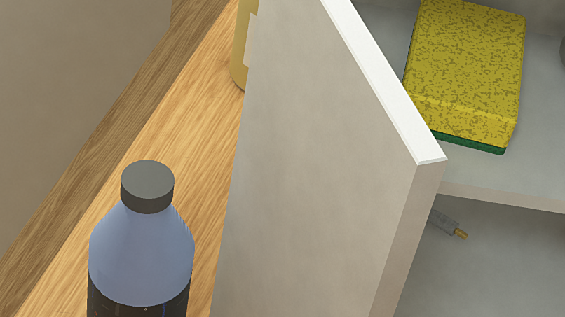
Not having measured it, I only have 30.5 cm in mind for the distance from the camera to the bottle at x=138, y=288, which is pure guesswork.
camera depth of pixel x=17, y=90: 158.5 cm
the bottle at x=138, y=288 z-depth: 65.5 cm
